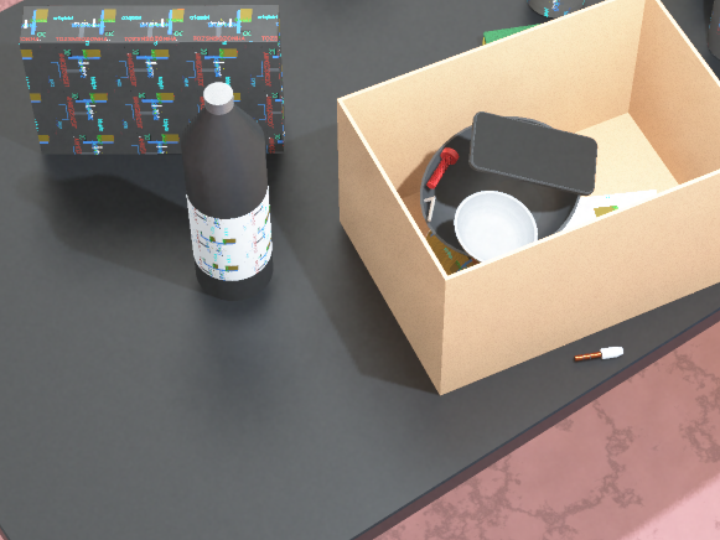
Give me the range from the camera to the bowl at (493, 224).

2.3 m

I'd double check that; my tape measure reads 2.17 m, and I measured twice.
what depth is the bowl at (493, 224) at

2.17 m

